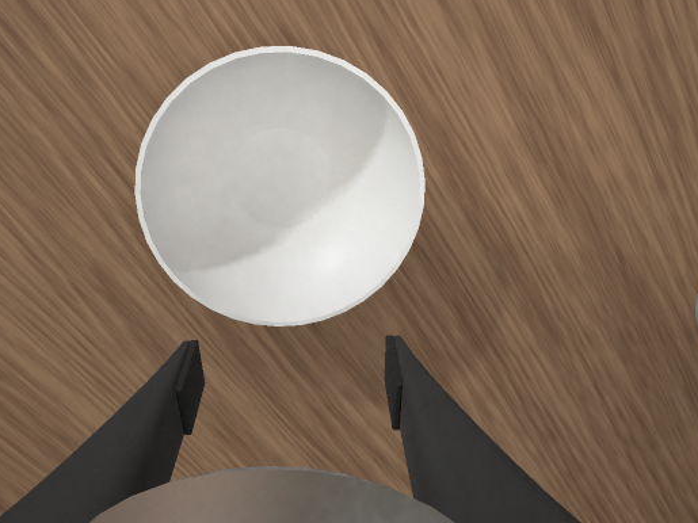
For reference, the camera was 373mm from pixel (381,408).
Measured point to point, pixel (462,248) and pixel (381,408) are 125mm apart.
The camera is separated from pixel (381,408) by 373mm.
